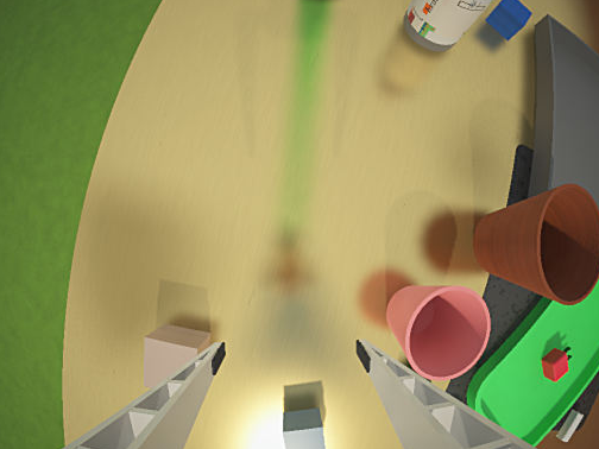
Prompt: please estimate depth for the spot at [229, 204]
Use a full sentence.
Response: The depth of the spot at [229, 204] is 0.275 m.

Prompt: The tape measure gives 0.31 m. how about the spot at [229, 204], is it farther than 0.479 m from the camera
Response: No

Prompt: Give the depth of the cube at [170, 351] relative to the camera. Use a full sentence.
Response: The distance between the lens and the cube at [170, 351] is 0.251 m.

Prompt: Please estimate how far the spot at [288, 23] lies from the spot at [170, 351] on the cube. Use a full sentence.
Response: The segment joining the spot at [170, 351] on the cube and the spot at [288, 23] has a length of 0.364 m.

